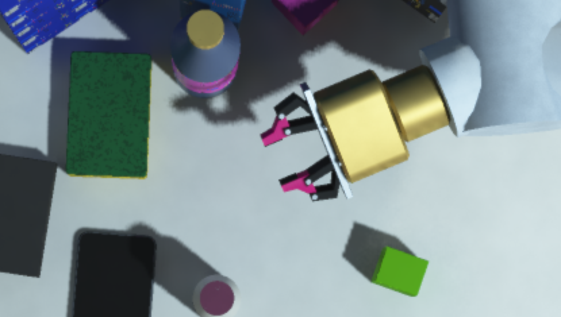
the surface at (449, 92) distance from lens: 163 centimetres
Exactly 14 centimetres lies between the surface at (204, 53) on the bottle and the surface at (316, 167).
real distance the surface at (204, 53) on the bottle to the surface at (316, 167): 14 centimetres
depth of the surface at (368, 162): 165 centimetres
